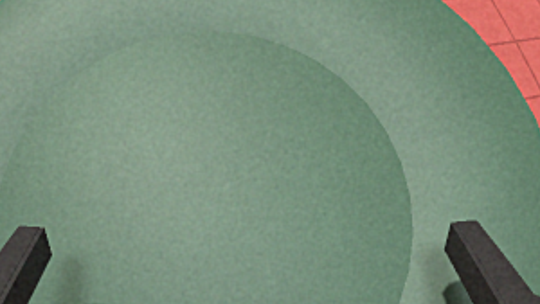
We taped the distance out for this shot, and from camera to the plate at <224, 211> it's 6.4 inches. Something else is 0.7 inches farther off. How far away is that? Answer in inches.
7.1
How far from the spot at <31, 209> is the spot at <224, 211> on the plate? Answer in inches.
2.8
